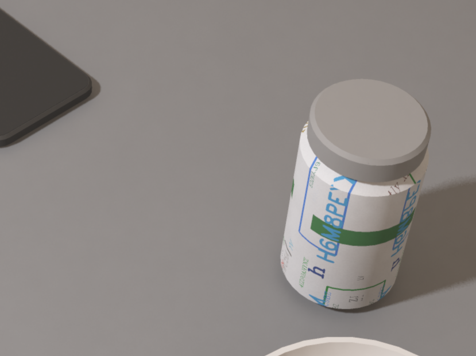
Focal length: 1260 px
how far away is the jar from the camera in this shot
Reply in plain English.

Somewhere near 22.6 inches.

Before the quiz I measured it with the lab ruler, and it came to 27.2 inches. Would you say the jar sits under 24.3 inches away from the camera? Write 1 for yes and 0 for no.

0

